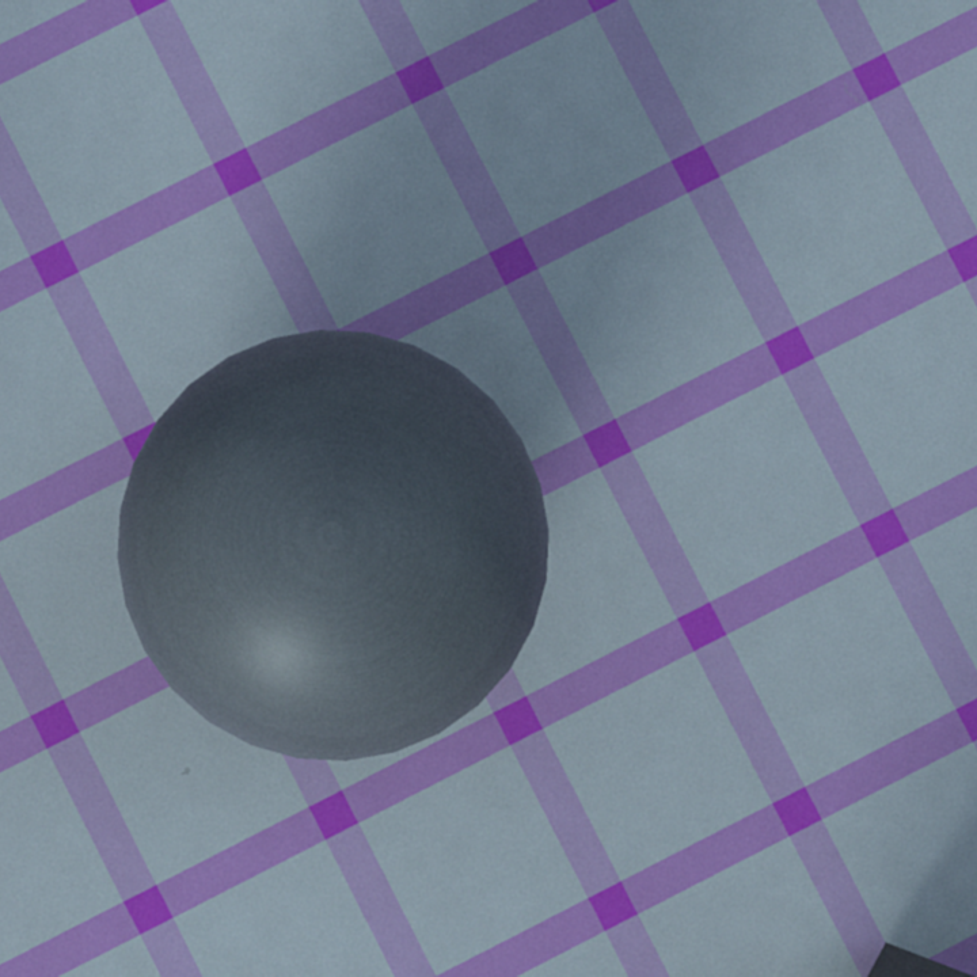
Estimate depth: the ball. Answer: 43.6 cm.
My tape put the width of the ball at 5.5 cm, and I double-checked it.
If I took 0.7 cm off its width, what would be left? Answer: 4.8 cm.
